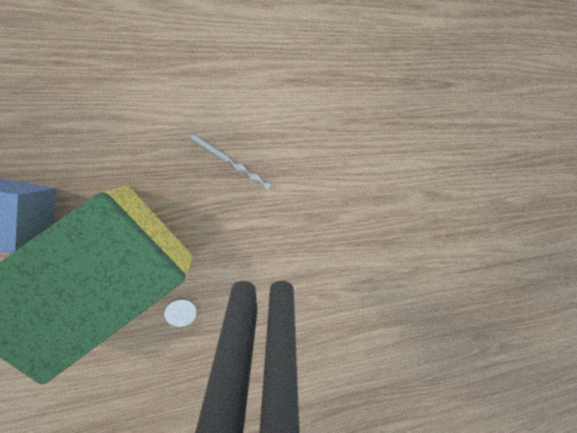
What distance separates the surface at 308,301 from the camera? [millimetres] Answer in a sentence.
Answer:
Measured from the camera, the surface at 308,301 is 201 millimetres away.
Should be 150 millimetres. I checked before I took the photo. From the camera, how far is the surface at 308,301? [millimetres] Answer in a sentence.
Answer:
The range from the camera to the surface at 308,301 is 150 millimetres.
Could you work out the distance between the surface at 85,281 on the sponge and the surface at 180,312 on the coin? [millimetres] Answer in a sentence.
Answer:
Taking depth into account, the surface at 85,281 on the sponge and the surface at 180,312 on the coin are 49 millimetres apart.
